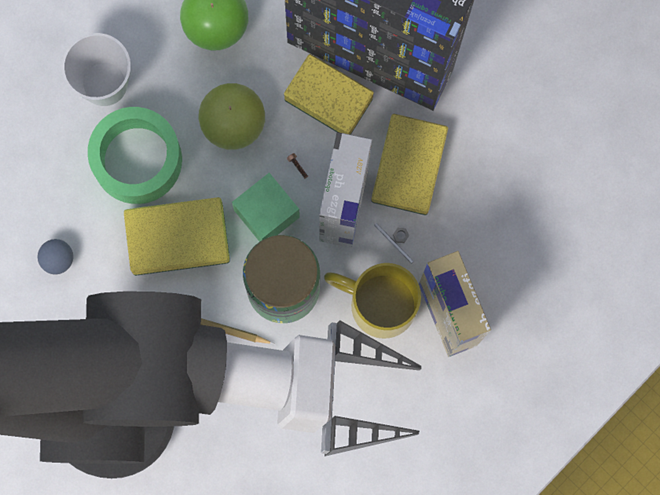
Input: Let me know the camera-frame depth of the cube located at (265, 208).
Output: 193 cm
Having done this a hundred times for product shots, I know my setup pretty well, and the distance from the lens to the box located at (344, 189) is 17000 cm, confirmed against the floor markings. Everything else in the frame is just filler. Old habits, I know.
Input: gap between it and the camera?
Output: That 17000 cm doesn't fit this picture. I'd estimate 181 cm.
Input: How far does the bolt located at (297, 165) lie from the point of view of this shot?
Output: 198 cm
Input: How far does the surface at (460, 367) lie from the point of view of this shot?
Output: 195 cm
